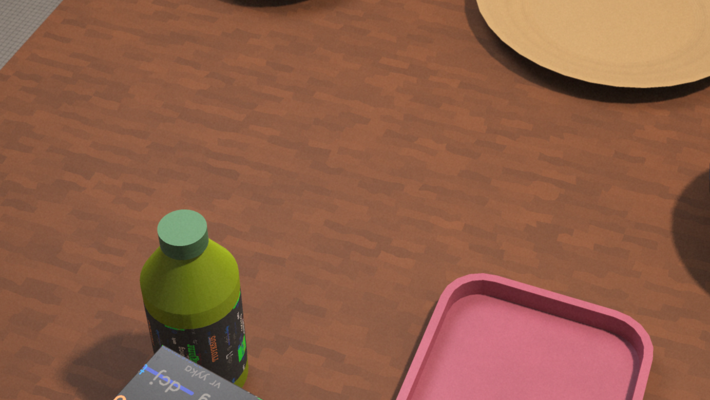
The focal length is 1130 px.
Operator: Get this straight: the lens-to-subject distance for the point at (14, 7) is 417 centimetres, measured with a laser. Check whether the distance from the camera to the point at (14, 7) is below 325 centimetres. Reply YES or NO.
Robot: NO.
